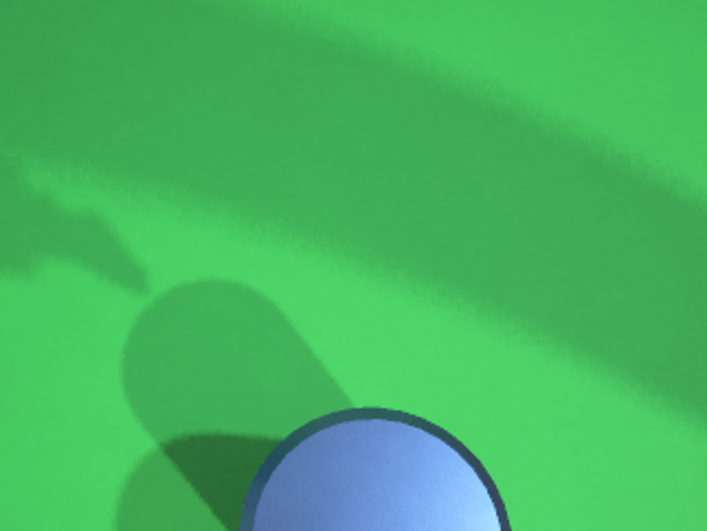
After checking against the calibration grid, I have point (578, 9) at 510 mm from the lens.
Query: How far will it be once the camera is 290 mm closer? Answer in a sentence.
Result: That would be 220 mm.
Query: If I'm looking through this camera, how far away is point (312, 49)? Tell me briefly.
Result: 483 mm.
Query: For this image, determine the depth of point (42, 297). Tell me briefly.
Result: Depth: 405 mm.
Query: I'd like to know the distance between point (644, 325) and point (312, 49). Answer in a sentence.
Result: It comes to 272 mm.
